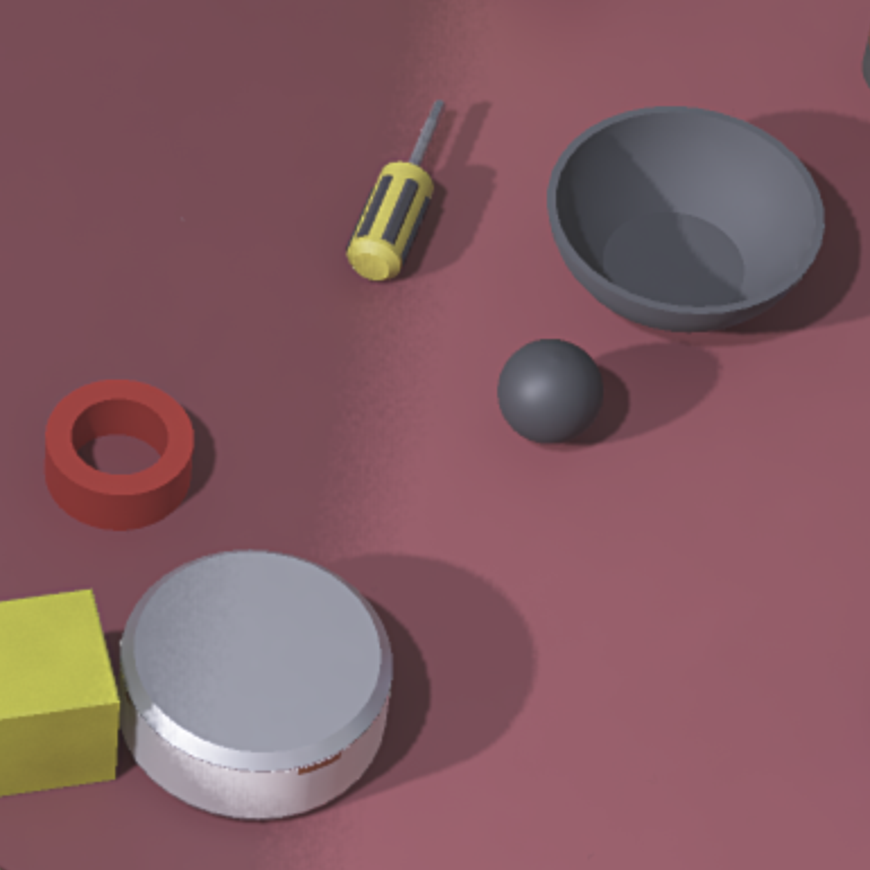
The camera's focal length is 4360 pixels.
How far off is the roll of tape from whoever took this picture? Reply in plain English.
The z-distance from the camera to the roll of tape is 1.45 meters.
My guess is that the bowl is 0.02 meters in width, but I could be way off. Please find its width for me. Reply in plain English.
Width-wise, the bowl comes in at 0.09 meters.
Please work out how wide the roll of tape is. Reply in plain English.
The roll of tape has a width of 0.05 meters.
